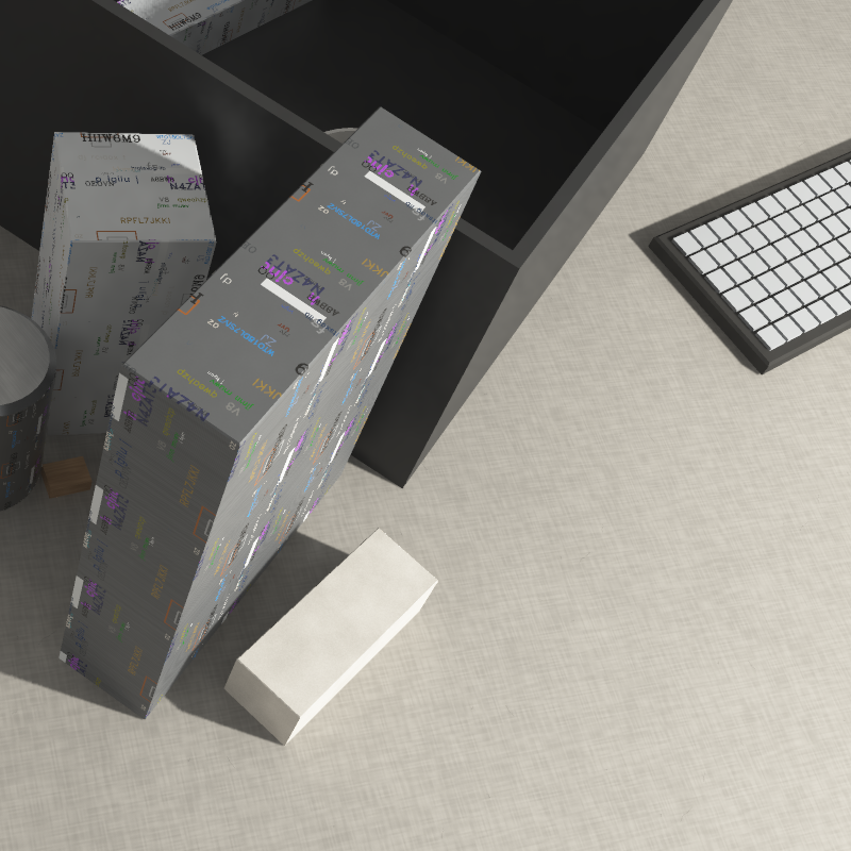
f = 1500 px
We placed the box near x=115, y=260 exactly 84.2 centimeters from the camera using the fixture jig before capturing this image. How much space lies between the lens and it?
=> 84.2 centimeters
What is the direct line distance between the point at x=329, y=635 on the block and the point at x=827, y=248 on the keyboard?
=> roughly 60.1 centimeters
